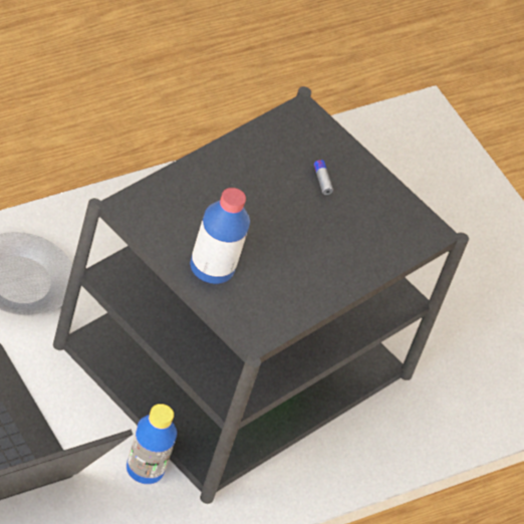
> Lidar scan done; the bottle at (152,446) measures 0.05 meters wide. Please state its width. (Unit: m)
0.05 meters
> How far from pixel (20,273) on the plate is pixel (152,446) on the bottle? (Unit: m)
0.39 meters
